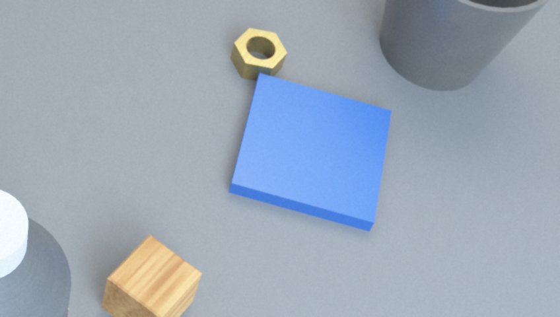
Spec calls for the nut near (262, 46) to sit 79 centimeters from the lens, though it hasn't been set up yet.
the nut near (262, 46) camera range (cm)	63
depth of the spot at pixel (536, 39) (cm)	69
